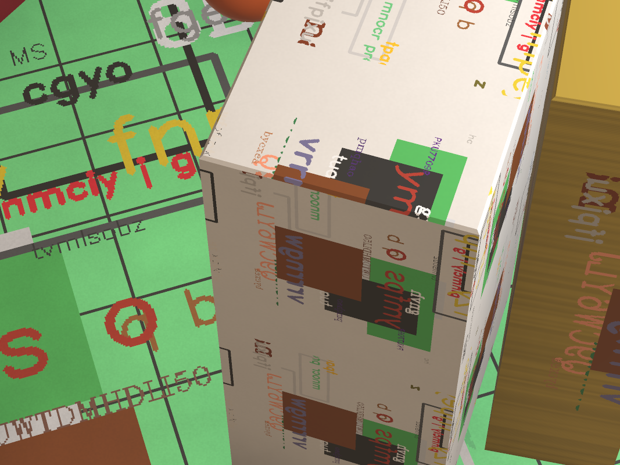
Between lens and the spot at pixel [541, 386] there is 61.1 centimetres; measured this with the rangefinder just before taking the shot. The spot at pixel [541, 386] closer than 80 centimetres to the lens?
Yes
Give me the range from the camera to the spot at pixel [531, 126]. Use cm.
Around 55.8 centimetres
